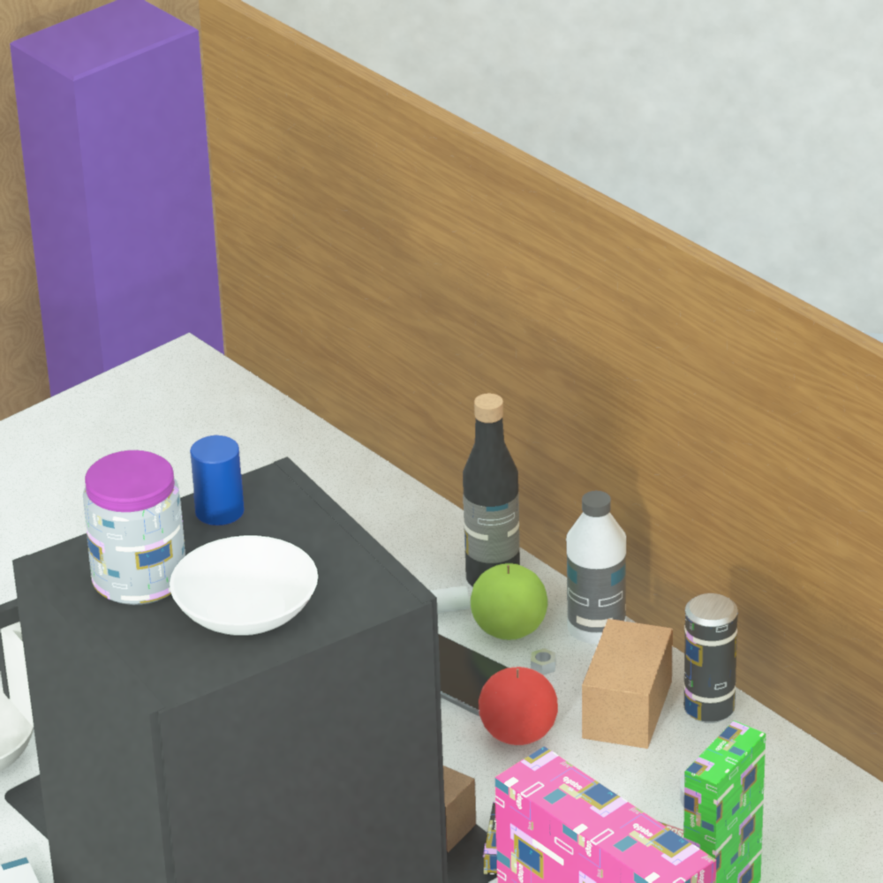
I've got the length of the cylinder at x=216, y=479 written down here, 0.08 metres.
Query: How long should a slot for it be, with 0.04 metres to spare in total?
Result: 0.12 metres
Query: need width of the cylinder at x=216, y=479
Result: ~0.04 metres
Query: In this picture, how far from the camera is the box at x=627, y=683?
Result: ~3.19 metres
